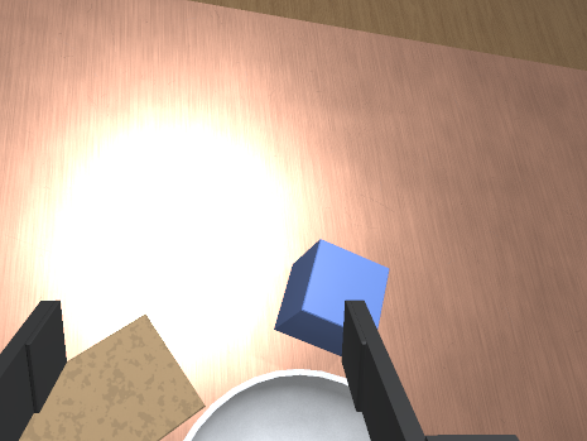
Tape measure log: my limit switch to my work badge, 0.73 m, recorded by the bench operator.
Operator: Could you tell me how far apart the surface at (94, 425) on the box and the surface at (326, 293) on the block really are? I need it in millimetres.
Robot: It's about 129 mm.
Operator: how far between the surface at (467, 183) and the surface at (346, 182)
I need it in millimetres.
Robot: approx 100 mm
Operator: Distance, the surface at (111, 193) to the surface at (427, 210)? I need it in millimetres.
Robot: Just about 214 mm.
